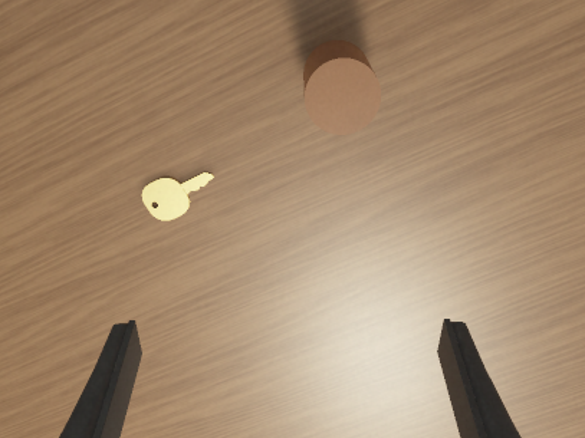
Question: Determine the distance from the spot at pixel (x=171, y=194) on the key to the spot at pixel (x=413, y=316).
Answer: About 6.7 inches

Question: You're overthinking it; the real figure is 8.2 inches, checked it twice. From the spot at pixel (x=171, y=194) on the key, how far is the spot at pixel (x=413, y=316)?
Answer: 8.2 inches

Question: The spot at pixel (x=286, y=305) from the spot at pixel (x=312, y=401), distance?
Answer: About 4 inches

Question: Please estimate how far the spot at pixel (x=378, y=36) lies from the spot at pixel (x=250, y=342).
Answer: About 9.9 inches

